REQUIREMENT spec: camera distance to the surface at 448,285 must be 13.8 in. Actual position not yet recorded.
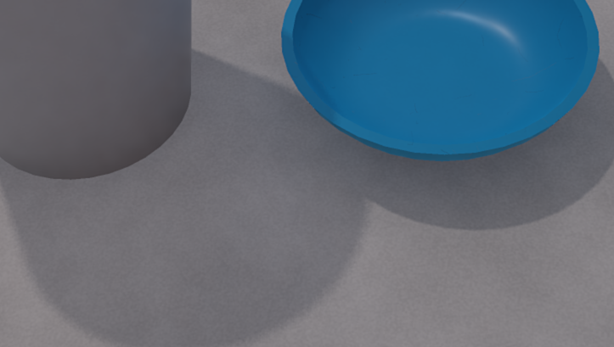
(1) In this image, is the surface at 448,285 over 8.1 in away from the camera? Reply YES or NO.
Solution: YES
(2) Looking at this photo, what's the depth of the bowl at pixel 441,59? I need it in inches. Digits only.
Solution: 11.4
